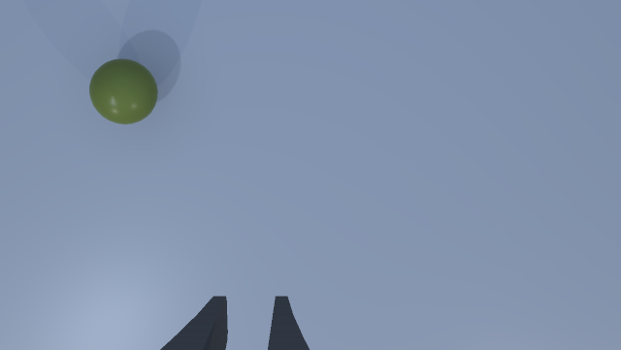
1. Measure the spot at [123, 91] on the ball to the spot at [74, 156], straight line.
7.8 cm
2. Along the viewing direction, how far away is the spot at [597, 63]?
34.2 cm
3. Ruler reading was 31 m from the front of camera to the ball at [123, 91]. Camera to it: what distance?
About 31.1 cm, going by the photo. Is 31 m a typo?
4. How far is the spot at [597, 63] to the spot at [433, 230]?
15 cm
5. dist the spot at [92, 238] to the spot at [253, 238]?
11.2 cm
